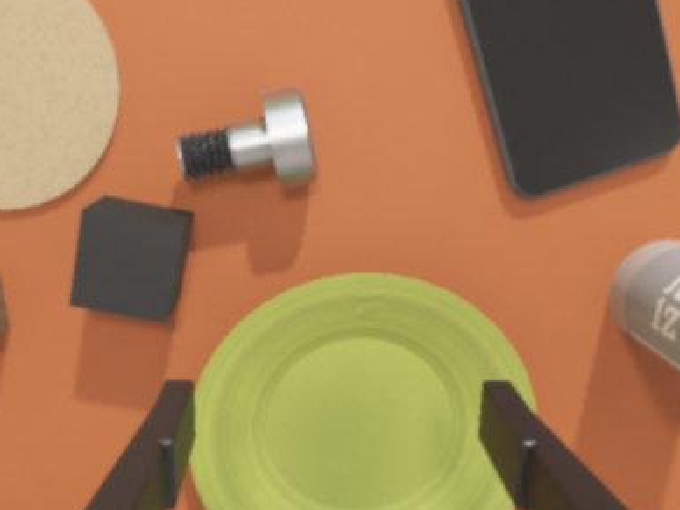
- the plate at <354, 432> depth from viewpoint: 333 millimeters
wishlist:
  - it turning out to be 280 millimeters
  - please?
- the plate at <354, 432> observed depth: 333 millimeters
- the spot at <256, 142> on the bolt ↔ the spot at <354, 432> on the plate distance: 141 millimeters
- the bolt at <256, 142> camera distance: 277 millimeters
